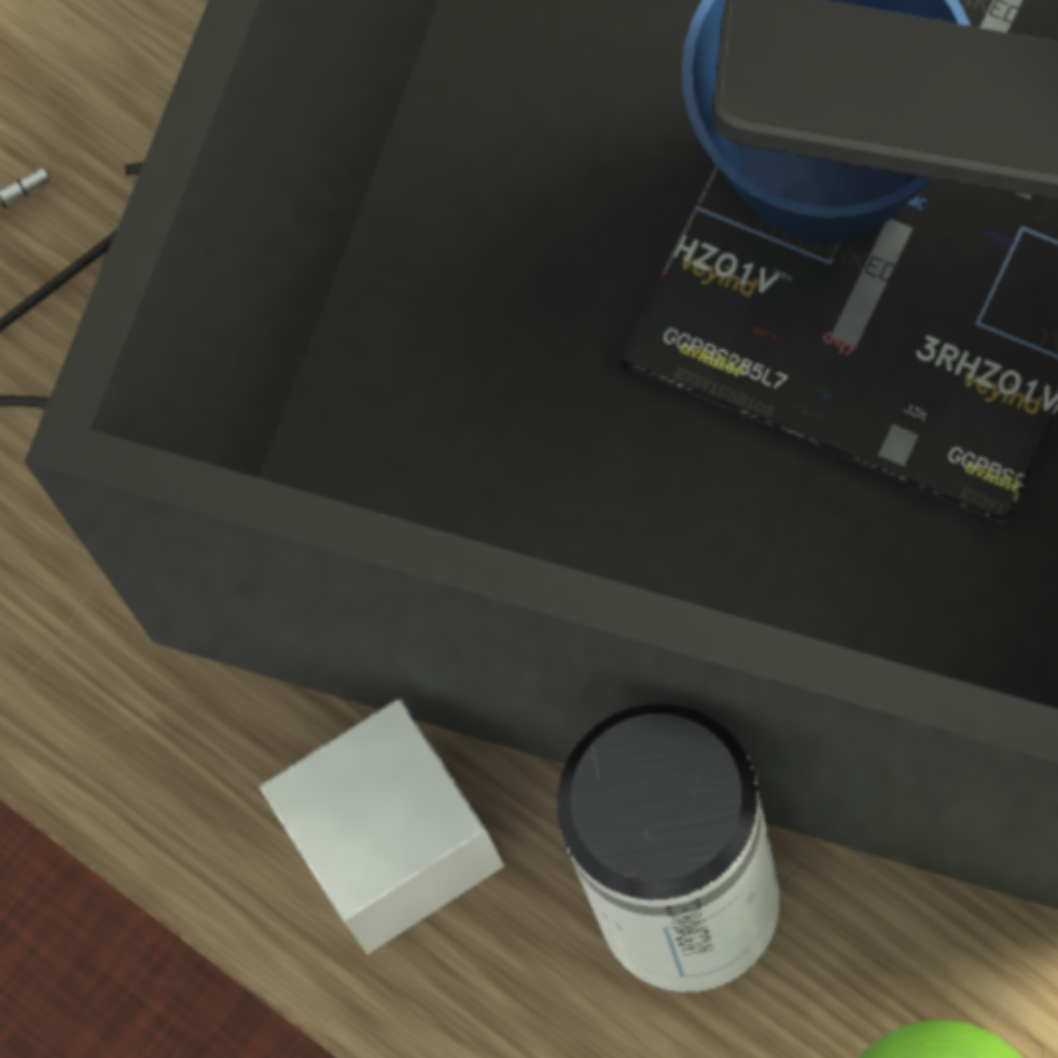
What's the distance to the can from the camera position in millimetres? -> 1011 mm
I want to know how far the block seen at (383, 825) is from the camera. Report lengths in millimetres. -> 1102 mm
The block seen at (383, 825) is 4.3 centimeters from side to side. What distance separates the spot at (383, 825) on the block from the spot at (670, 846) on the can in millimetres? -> 118 mm
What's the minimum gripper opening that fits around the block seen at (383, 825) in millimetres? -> 43 mm
